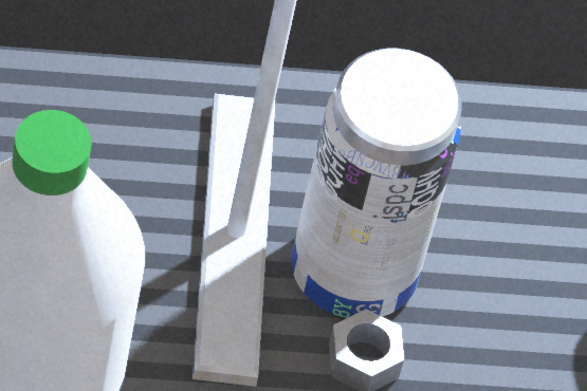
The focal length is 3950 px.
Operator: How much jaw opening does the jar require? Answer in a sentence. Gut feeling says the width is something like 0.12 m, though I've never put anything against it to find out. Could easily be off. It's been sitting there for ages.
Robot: The physical width of the jar comes out to 0.06 m.
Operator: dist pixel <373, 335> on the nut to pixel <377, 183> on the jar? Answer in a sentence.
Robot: Measured in 3D, the distance from pixel <373, 335> on the nut to pixel <377, 183> on the jar is 0.11 m.
